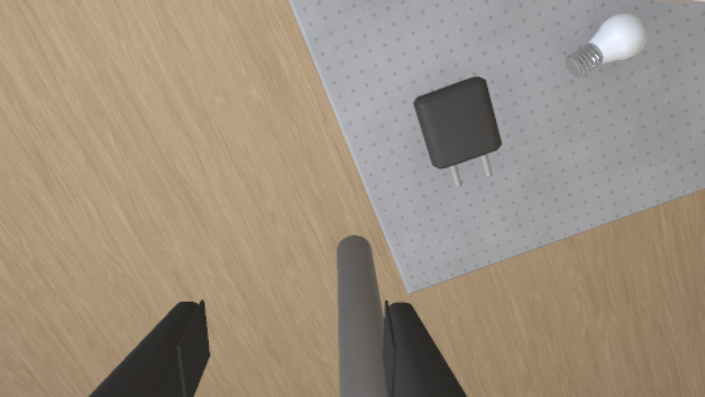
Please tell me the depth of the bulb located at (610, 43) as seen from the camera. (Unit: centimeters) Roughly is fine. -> 25
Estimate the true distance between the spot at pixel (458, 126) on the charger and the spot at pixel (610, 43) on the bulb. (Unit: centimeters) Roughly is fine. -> 9
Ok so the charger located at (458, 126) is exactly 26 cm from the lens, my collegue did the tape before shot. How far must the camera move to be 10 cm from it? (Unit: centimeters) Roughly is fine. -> 16
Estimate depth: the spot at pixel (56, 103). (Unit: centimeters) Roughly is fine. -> 104
